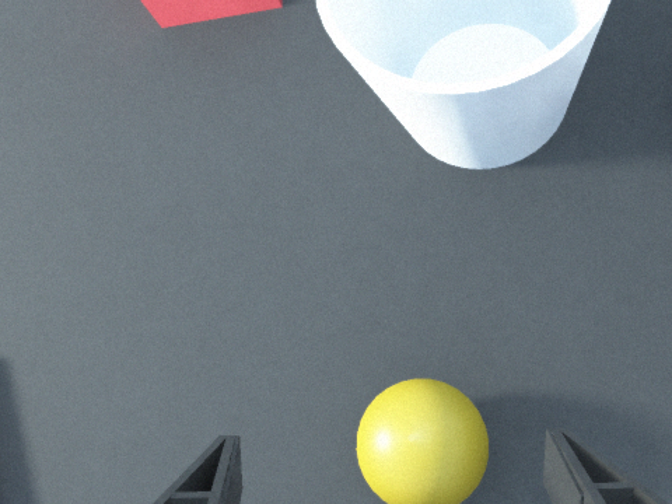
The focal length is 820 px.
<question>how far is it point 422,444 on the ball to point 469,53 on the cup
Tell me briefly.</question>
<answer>Somewhere around 15.1 centimetres.</answer>
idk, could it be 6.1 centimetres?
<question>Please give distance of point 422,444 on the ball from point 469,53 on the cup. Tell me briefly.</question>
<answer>About 15.1 centimetres apart.</answer>
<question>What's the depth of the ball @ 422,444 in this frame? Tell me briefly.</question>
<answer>Maybe 22.8 centimetres.</answer>
